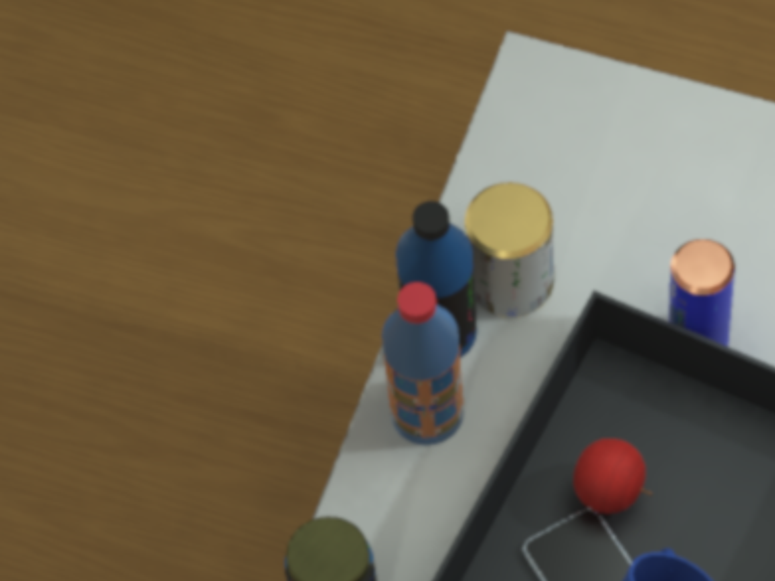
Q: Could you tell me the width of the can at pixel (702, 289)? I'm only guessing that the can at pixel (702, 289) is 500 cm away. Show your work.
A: Depth ≈ 260.0 cm
Endpoints: (670, 288), (732, 293)
Apparent span = √((732 - 670)² + (293 - 288)²) = 62 px
Focal length ≈ 3170 px
Real span = depth · apparent span / focal length = 260.0 · 62 / 3170 = 5.1 cm
